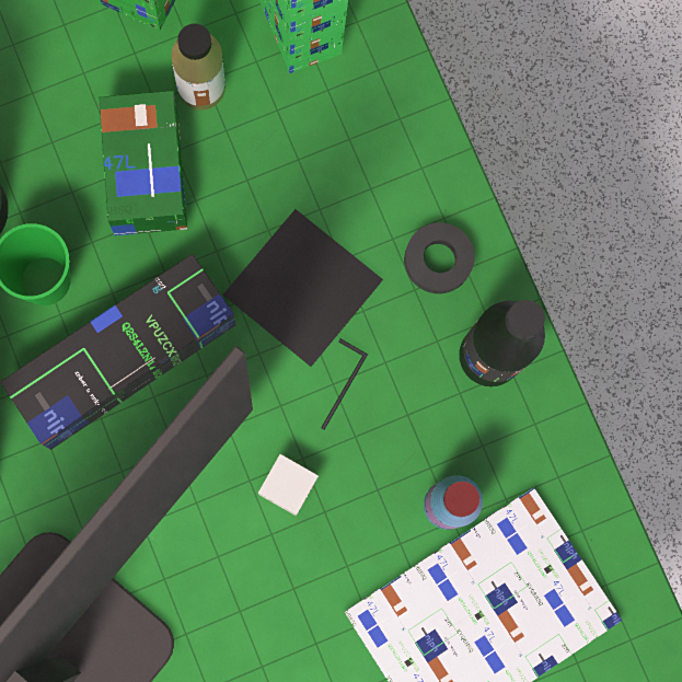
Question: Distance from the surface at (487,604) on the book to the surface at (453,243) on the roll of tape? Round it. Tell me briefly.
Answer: Looks like 34 cm.

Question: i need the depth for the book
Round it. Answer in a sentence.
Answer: It's about 152 cm away.

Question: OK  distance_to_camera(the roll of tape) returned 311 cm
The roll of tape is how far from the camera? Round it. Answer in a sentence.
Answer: It's 311 cm.

